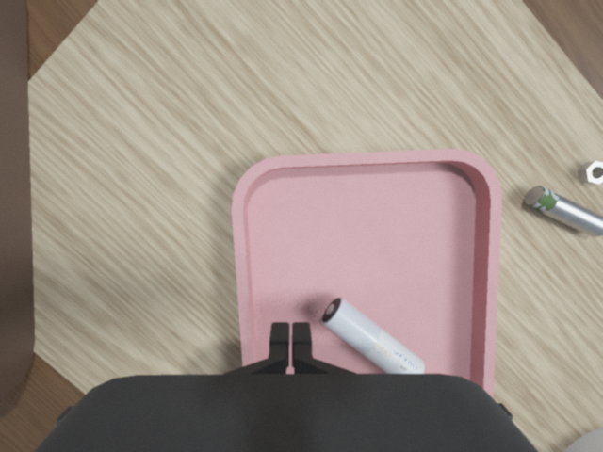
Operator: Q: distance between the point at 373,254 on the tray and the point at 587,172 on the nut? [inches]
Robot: About 5.7 inches apart.
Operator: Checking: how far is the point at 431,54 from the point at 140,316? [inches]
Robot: The distance is about 10.1 inches.
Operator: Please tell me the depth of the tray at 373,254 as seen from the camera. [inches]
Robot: I'd estimate 8.1 inches.
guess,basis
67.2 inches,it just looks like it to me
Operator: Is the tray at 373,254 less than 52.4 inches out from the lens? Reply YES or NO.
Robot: YES
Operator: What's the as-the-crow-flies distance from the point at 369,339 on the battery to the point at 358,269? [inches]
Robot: Roughly 1.7 inches in a straight line.
